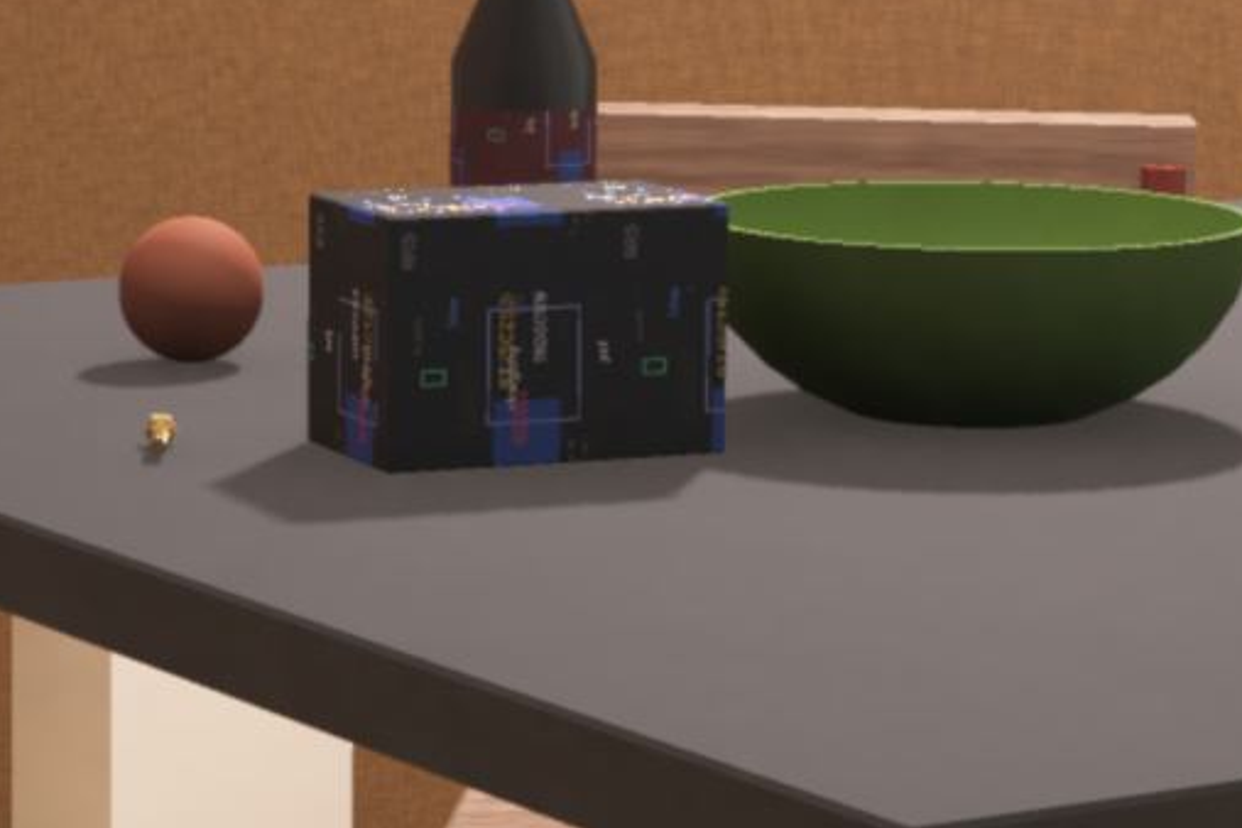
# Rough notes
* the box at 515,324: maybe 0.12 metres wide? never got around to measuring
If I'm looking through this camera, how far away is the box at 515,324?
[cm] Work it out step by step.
True span ≈ 9.2 cm
Endpoints: (511, 187), (522, 464)
Span in the image = √((522 - 511)² + (464 - 187)²) = 277 px
Focal length ≈ 5290 px
Depth = focal length · true span / span in the image = 5290 · 9.2 / 277 = 175.7 cm
